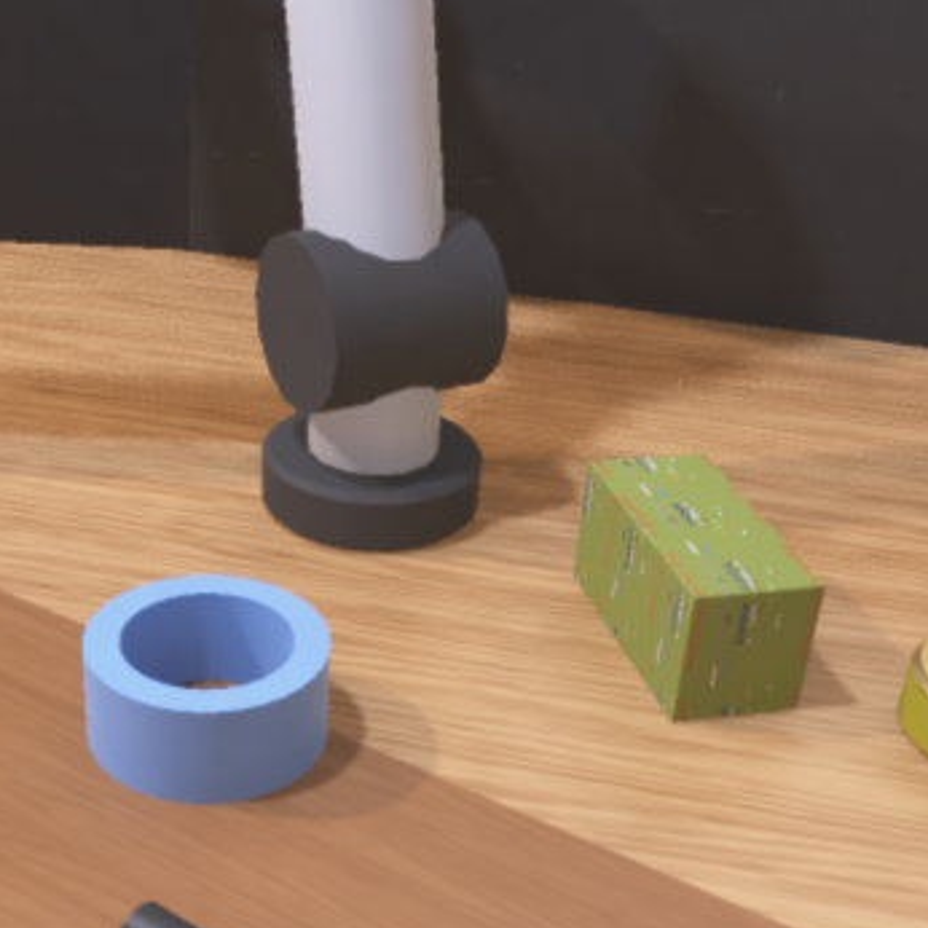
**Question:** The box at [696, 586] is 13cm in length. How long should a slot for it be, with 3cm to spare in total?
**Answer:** 16cm

